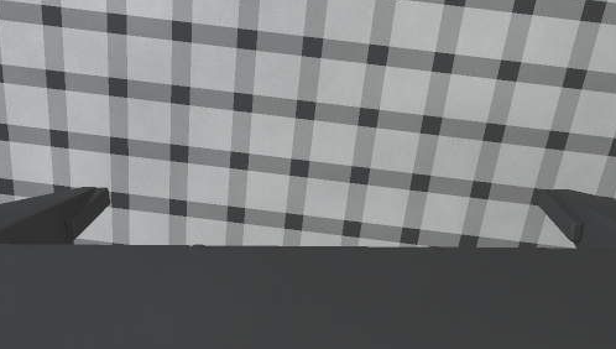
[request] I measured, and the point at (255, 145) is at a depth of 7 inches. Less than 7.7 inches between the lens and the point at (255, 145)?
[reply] Yes
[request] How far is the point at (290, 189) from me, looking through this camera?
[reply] 7.2 inches
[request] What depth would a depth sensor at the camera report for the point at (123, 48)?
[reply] 6.6 inches
